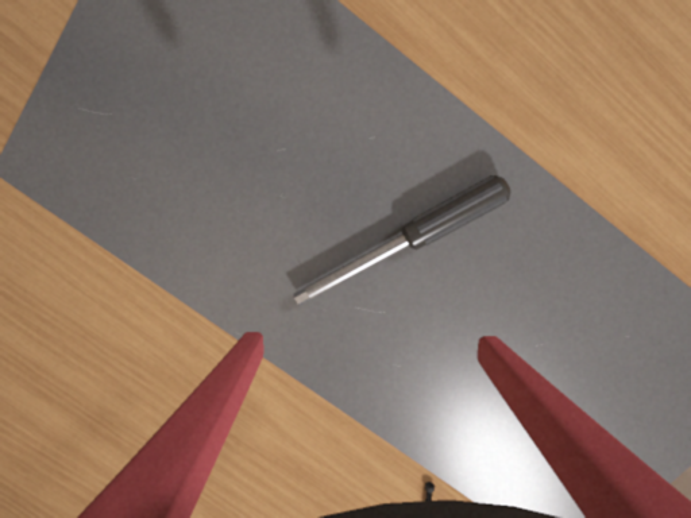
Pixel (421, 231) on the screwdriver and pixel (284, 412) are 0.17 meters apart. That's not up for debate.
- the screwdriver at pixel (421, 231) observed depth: 0.24 meters
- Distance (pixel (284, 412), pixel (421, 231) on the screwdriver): 0.17 meters
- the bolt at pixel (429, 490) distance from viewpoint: 0.296 meters
